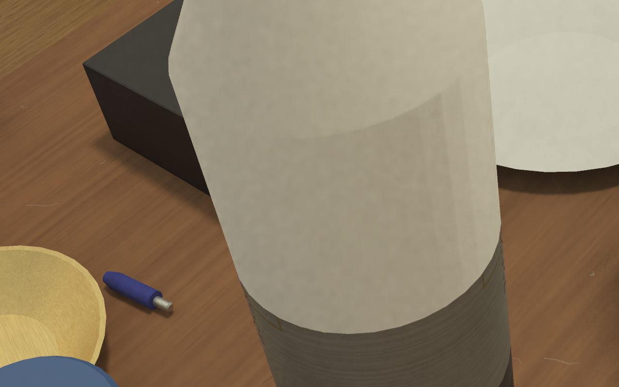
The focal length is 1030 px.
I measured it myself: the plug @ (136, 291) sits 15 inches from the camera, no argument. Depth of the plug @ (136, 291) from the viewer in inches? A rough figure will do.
15 inches
